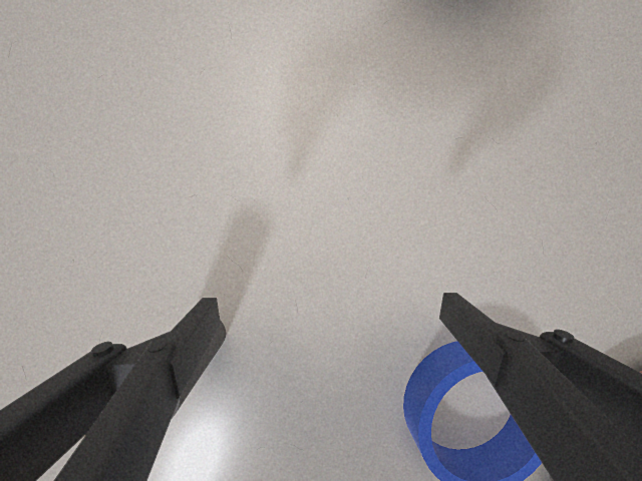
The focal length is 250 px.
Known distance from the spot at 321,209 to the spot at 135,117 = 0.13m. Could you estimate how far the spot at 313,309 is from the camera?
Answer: ~0.17m
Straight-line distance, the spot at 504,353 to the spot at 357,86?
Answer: ~0.17m
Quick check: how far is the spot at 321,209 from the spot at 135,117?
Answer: 0.13m
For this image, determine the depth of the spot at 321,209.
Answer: ~0.17m
